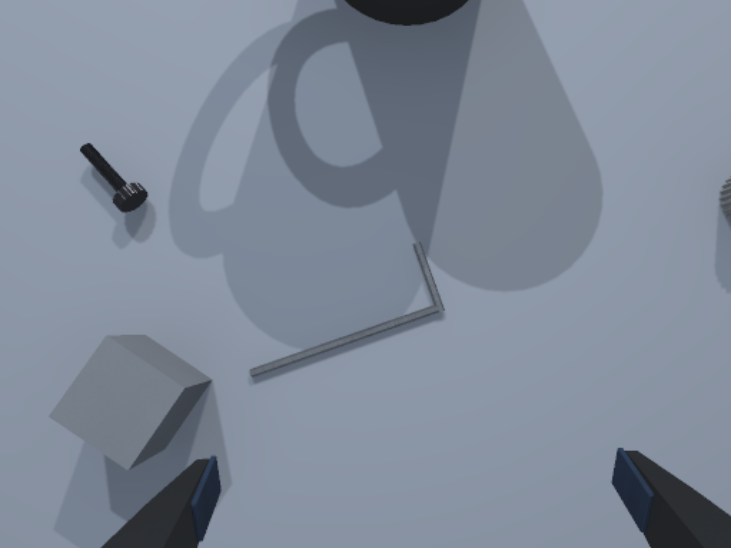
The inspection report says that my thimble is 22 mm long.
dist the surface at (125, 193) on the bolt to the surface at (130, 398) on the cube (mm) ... 74
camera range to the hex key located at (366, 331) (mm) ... 200
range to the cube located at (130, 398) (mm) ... 170
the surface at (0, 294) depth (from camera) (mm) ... 205
